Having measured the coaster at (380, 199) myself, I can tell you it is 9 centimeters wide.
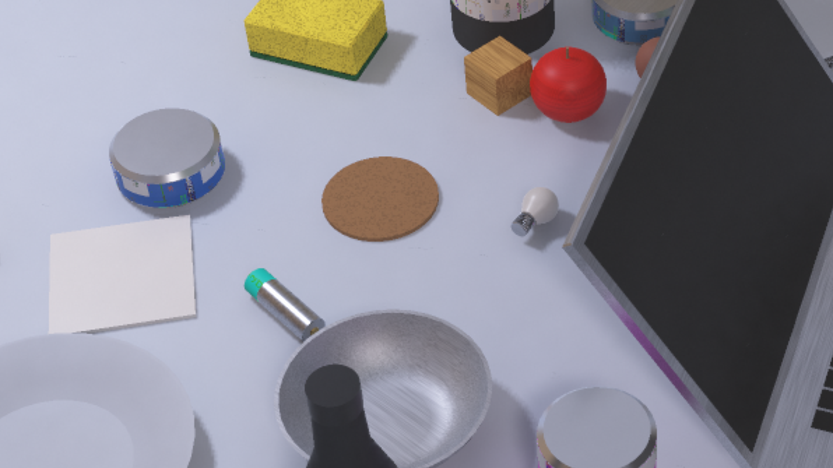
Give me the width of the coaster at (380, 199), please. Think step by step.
Physical span = 9.0 cm (from the question)
No estimate is needed, so the answer is 9.0 cm.
